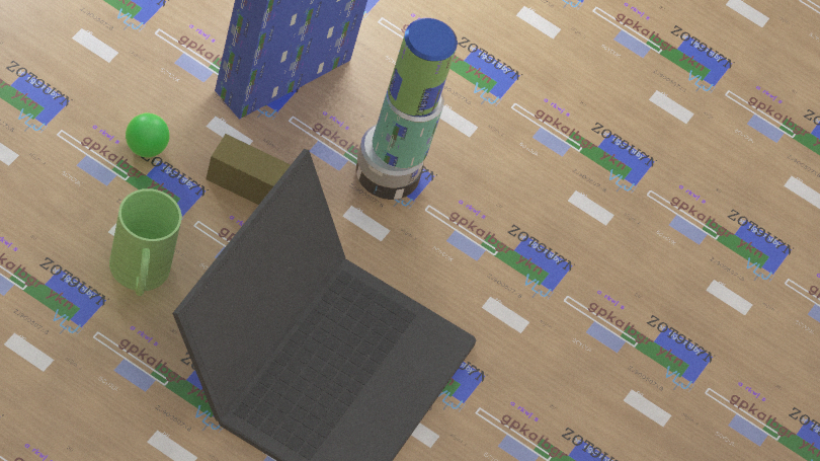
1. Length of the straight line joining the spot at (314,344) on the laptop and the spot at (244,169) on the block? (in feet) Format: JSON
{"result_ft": 0.8}
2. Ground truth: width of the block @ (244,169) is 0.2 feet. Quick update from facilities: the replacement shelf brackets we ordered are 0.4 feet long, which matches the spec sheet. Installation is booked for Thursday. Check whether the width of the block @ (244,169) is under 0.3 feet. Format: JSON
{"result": true}
